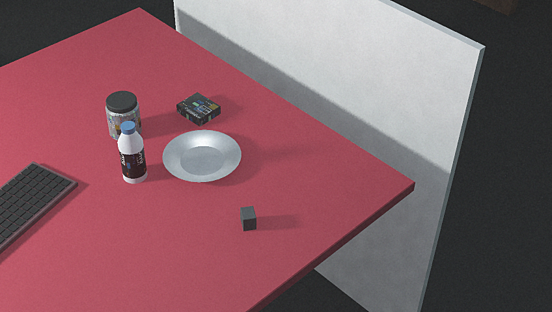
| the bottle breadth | 0.05 m |
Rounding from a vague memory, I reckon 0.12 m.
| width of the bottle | 0.05 m |
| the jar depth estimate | 1.66 m |
